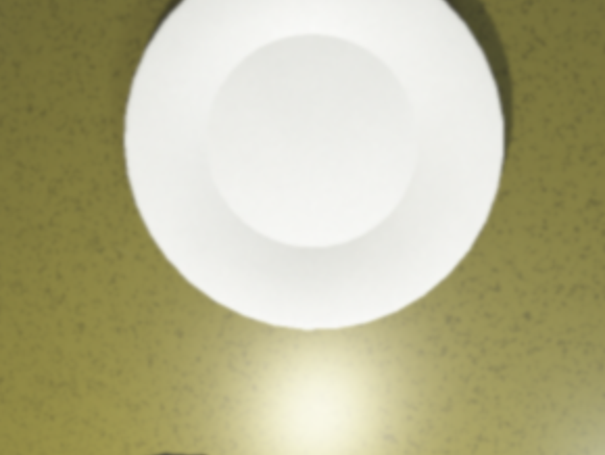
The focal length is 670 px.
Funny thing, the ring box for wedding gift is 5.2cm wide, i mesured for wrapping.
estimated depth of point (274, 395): 42.3cm.
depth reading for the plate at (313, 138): 37.4cm.
